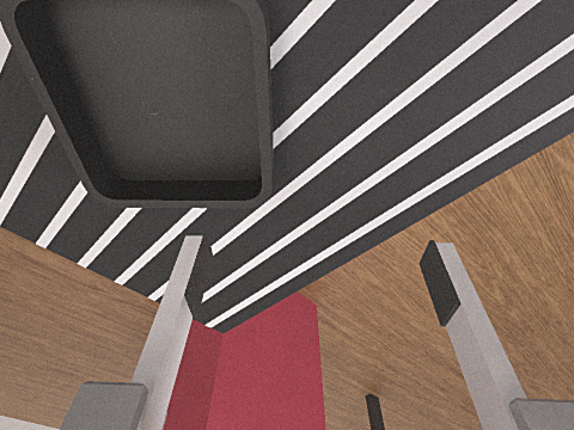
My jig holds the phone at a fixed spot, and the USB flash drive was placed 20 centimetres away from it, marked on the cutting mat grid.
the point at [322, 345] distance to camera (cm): 221
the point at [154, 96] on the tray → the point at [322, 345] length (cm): 229
